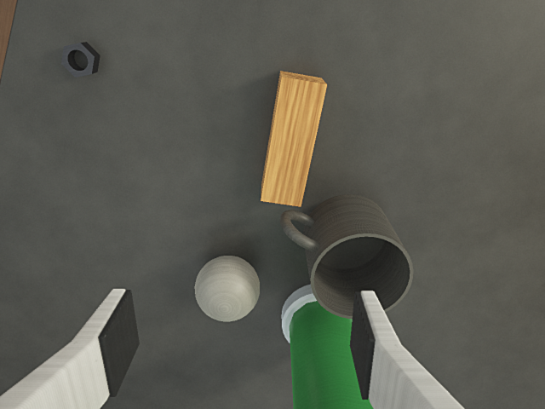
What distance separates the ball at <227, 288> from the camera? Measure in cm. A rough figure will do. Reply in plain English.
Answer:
I'd say 39 cm.
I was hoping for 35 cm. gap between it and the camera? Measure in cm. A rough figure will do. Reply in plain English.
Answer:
39 cm, roughly.
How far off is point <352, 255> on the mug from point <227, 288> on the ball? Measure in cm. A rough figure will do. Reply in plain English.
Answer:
14 cm
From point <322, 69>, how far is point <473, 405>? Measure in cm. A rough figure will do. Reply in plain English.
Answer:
I get 48 cm.
